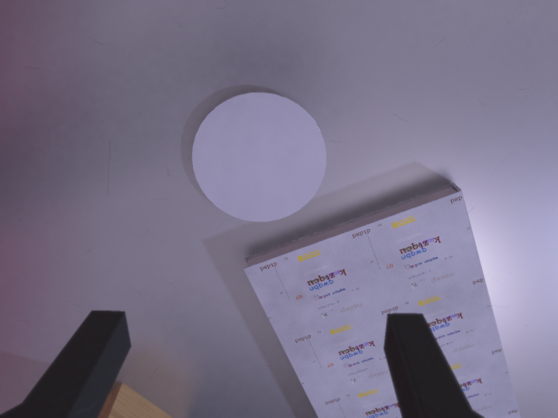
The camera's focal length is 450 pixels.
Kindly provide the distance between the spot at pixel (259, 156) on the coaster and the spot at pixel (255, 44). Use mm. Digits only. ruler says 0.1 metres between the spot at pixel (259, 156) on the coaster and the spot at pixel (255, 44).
100

